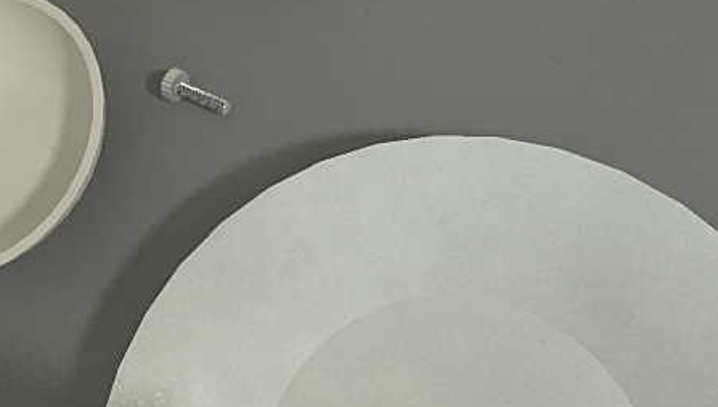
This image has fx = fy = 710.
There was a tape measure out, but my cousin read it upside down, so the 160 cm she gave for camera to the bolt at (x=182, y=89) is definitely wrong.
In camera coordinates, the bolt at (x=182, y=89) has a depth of 21 cm.
